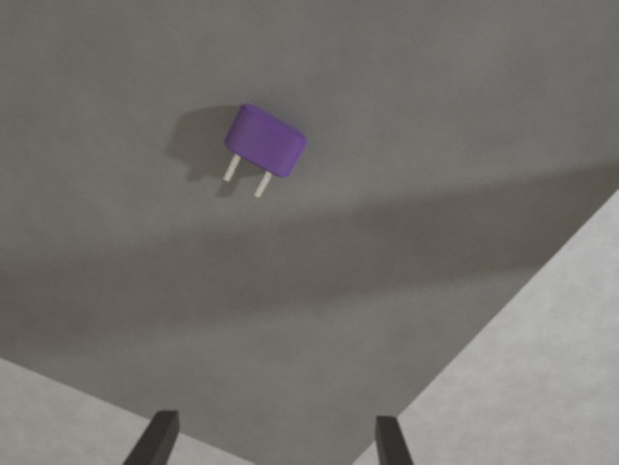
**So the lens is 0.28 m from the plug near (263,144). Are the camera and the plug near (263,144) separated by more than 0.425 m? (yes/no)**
no

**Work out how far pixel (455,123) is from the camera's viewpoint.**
0.296 m

